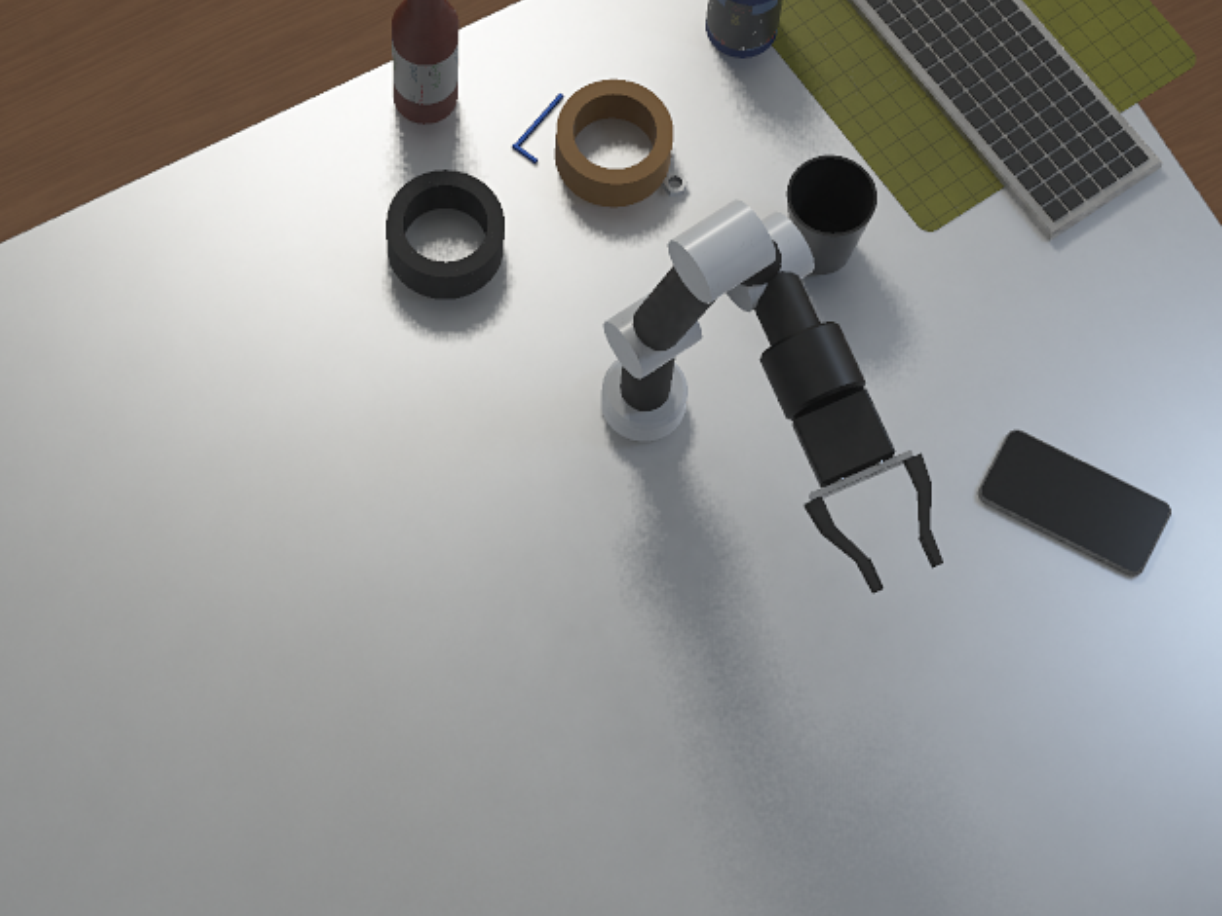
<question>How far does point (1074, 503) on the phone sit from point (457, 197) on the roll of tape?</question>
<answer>Close to 0.6 meters.</answer>
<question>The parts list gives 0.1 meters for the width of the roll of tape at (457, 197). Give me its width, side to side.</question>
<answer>0.1 meters, going by the figure you gave.</answer>
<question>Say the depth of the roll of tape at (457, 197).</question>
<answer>3.3 meters.</answer>
